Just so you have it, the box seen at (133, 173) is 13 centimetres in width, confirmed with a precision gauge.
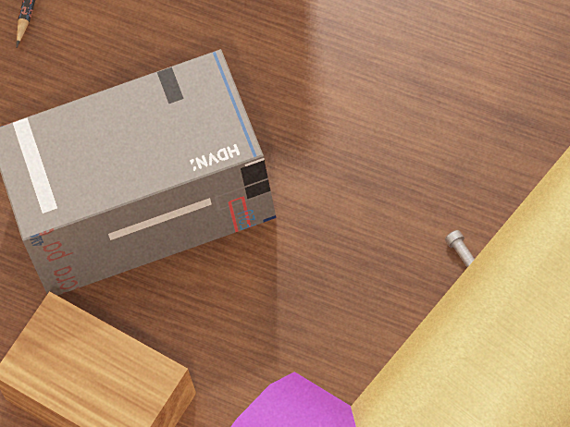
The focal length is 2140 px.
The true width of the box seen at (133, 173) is 13 centimetres.
